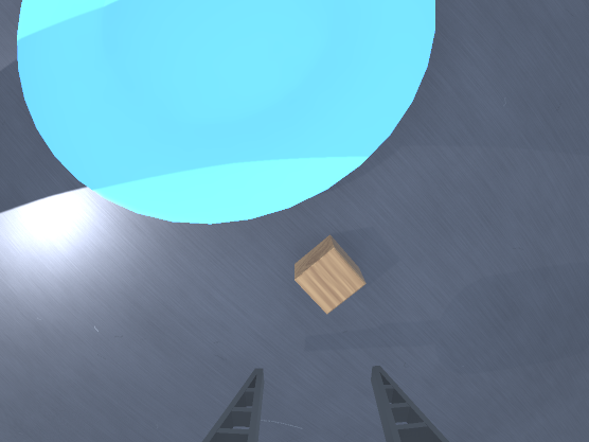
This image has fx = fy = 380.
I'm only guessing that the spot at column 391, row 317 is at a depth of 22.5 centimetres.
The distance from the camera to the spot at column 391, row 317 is 19.3 centimetres.
